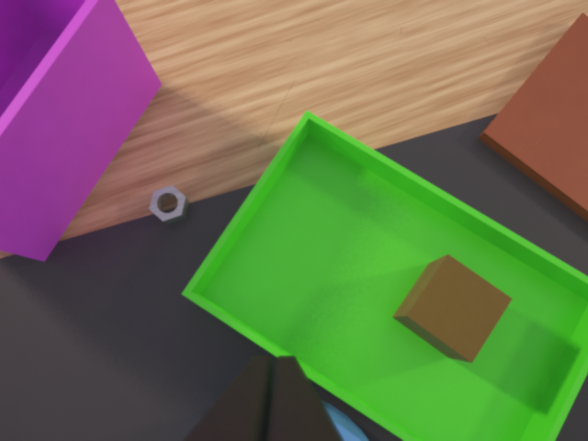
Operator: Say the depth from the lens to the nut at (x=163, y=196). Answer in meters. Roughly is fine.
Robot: 0.24m
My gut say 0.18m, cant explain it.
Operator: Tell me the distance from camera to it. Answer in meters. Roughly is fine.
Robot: 0.24m
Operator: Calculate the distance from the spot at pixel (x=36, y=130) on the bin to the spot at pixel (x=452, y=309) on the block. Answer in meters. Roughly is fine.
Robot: 0.18m
